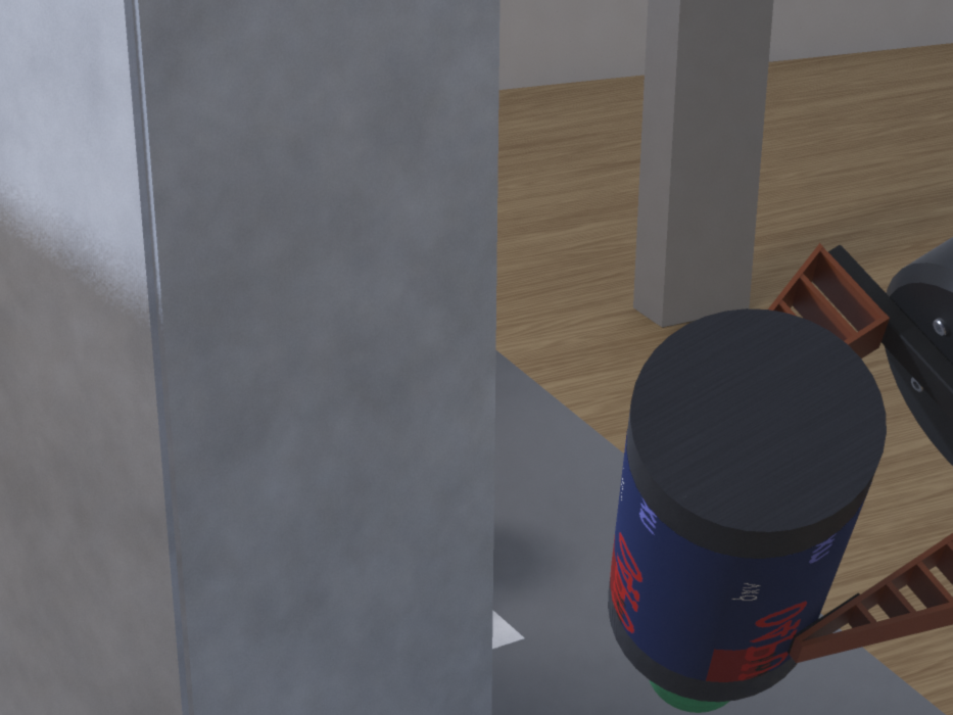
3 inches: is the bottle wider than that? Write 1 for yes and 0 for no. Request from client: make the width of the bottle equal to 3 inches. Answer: 0
